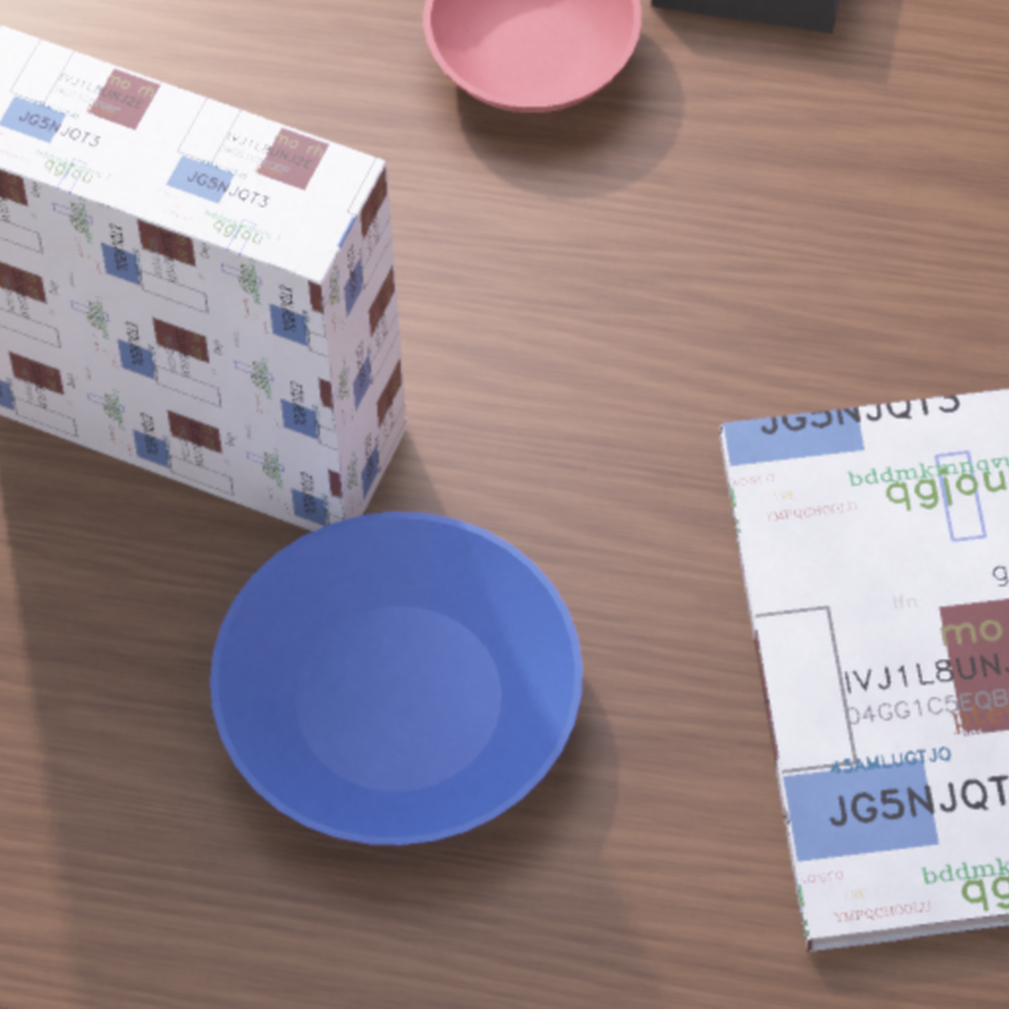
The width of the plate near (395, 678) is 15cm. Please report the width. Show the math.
Actual size = 15.0 cm (as stated)
No estimate is needed, so the answer is 15.0 cm.
